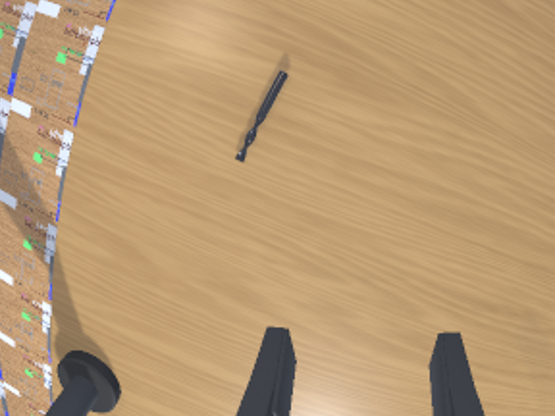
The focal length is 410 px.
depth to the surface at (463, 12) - 30.3 cm
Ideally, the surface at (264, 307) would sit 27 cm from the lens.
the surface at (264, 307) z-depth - 41 cm
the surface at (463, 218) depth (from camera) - 35.5 cm
